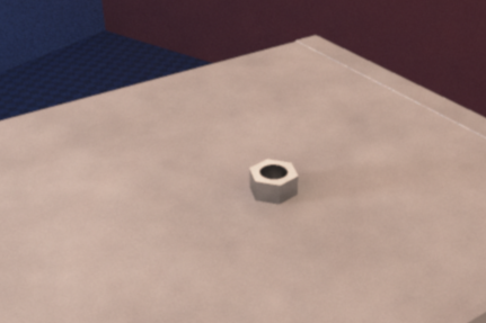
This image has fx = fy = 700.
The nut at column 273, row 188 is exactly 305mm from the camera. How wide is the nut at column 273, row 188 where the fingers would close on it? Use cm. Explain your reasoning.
Depth ≈ 30.5 cm (as stated)
Edge pixels: (249, 181), (297, 181)
Span in pixels = 297 - 249 = 48 px
Physical span = depth × span in pixels / focal length = 30.5 × 48 / 700 = 2.1 cm
